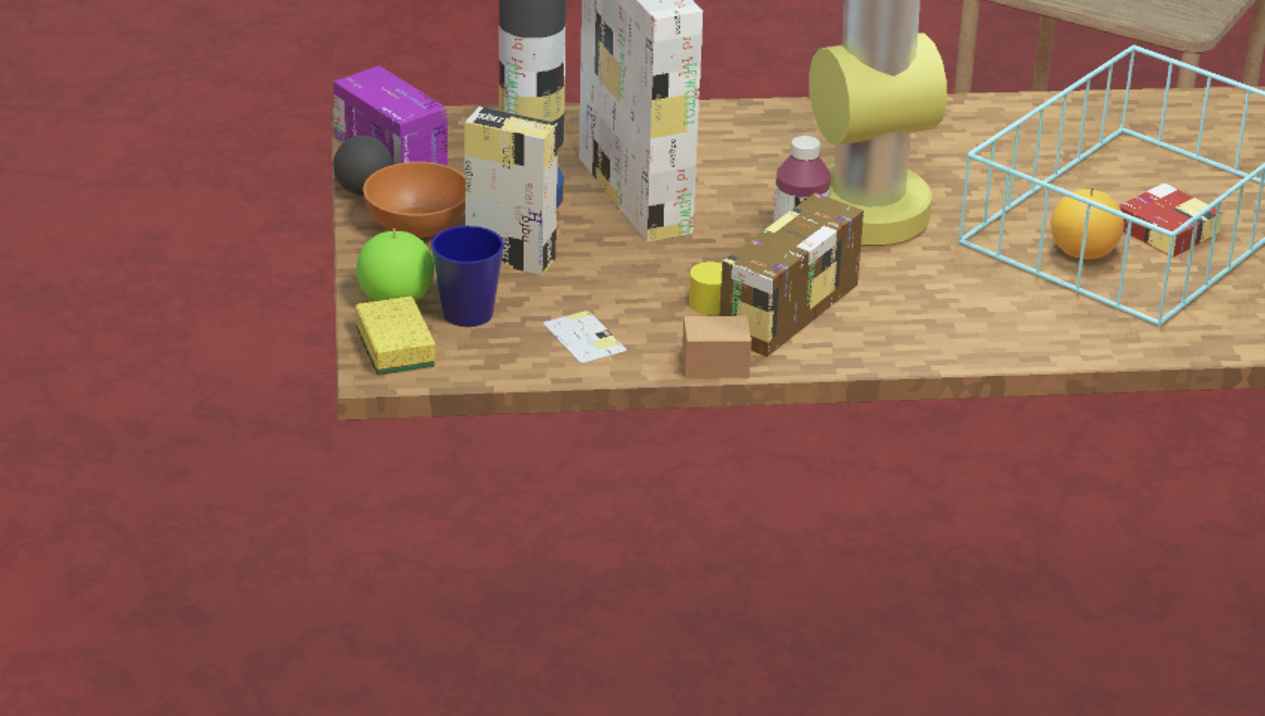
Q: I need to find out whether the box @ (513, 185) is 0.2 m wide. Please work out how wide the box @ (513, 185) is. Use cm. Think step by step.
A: Distance from the camera ≈ 296.1 cm
Edge pixels: (466, 191), (555, 191)
Apparent span = 555 - 466 = 89 px
Focal length ≈ 2790 px
Actual span = distance from the camera × apparent span / focal length = 296.1 × 89 / 2790 = 9.4 cm
